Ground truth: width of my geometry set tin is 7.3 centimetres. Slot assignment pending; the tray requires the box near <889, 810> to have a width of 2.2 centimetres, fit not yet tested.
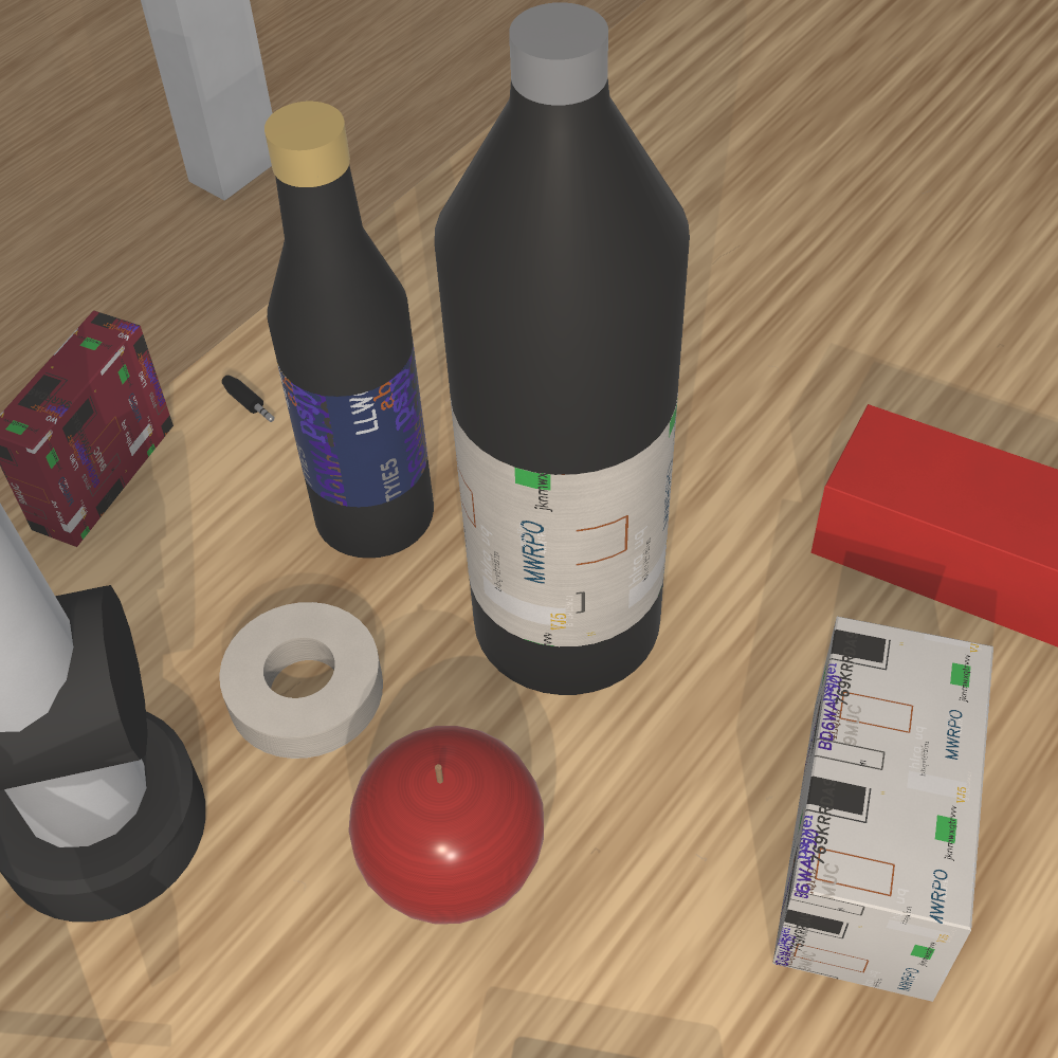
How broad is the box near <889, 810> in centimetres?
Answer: Looks like 6.6 centimetres.
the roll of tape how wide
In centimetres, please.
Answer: I'd estimate 7 centimetres.
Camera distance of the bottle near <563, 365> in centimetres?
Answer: Estimated at 48.7 centimetres.
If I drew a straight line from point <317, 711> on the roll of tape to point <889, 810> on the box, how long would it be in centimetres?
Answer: approx 24.6 centimetres
